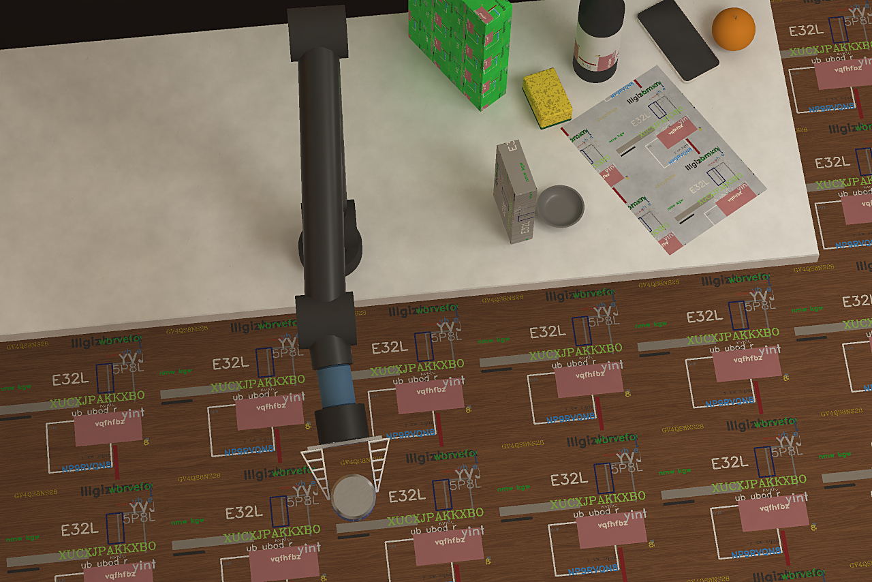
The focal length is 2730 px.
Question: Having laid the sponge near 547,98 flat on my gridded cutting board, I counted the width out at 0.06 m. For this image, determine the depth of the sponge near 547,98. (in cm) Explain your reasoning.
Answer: Actual size = 6.0 cm, as given
Endpoints: (530, 106), (564, 90)
Size in the image = sqrt((564 - 530)**2 + (106 - 90)**2) = 38 px
Depth = focal length * actual size / size in the image = 2730 * 6.0 / 38 = 431.1 cm
